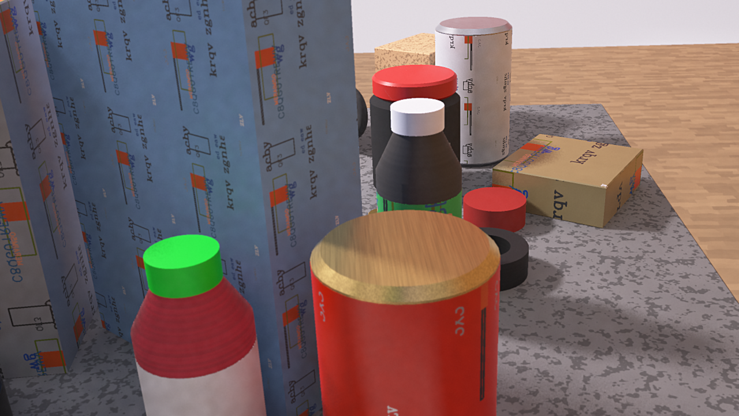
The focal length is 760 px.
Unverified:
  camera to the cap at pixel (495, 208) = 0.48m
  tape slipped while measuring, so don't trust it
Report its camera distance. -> 0.546m
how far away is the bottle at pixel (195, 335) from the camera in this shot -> 0.297m
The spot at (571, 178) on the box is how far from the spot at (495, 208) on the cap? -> 0.063m
